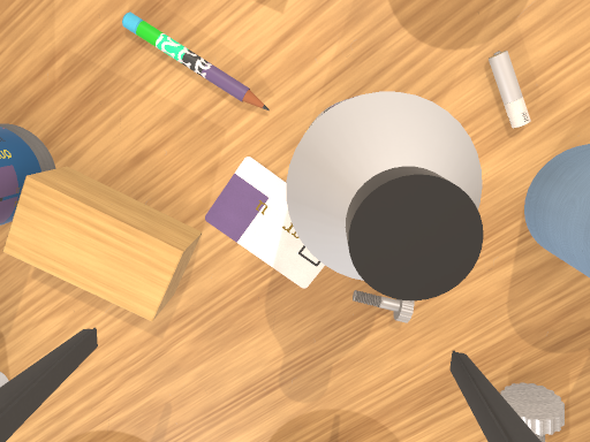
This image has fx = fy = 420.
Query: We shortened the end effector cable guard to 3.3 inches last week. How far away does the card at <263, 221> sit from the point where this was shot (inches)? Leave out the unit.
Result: 11.2
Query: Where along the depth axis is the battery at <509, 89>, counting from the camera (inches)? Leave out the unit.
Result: 9.6
